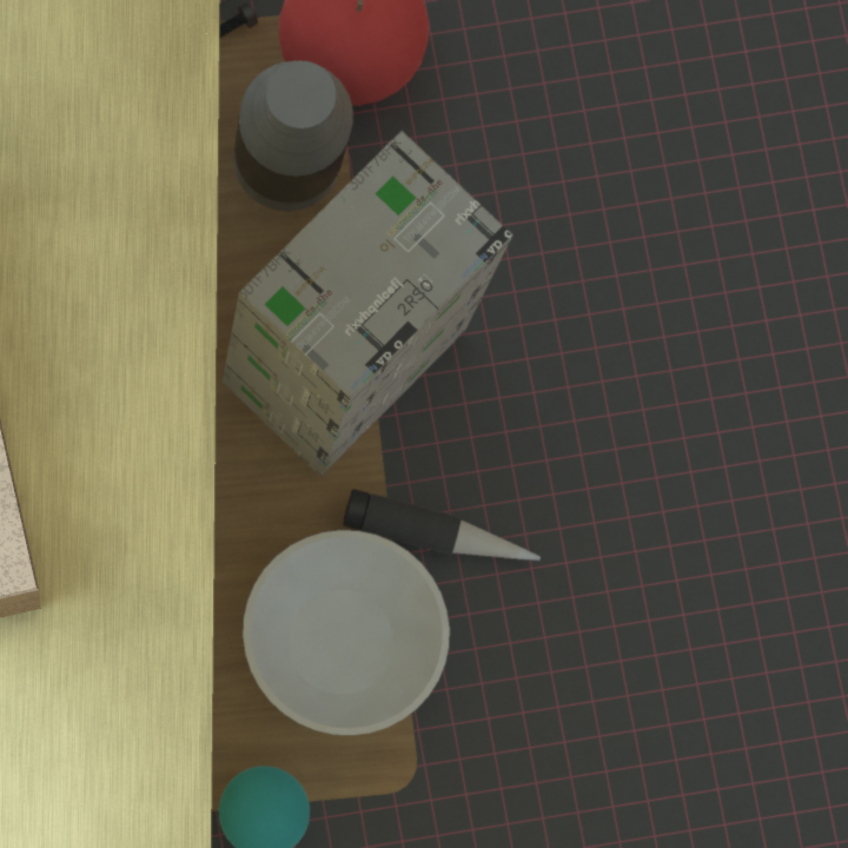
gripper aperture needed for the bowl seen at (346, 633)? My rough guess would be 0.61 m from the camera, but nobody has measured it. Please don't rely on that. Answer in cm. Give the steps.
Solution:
Distance: about 152.2 cm
Opposite edges: (244, 632), (448, 632)
Size in pixels = 448 - 244 = 204 px
Focal length: about 3470 px
Real size = distance * size in pixels / focal length = 152.2 * 204 / 3470 = 8.9 cm
